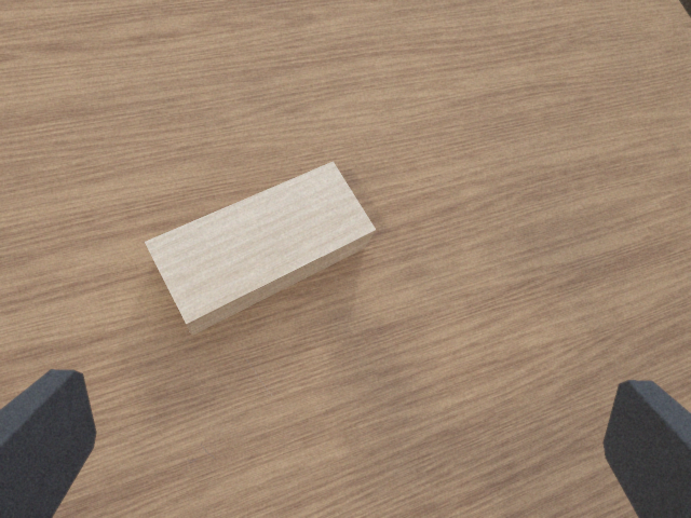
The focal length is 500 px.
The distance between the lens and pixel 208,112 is 249 millimetres.
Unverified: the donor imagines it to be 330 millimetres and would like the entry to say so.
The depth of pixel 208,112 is 249 millimetres.
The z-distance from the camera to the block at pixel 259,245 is 207 millimetres.
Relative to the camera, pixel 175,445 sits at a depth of 196 millimetres.
